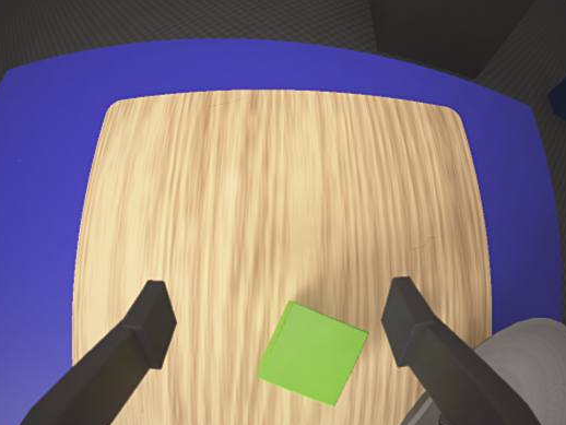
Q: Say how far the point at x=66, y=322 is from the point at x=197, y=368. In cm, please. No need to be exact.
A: Around 9 cm, point to point.
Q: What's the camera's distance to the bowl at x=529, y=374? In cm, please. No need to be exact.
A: Depth: 12 cm.
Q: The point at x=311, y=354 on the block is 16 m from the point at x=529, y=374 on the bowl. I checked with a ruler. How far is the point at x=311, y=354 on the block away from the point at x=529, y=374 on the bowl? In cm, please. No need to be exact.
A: Roughly 16 cm. The 16 m figure must have the wrong number or unit.
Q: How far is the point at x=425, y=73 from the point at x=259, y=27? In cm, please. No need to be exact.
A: I get 133 cm.
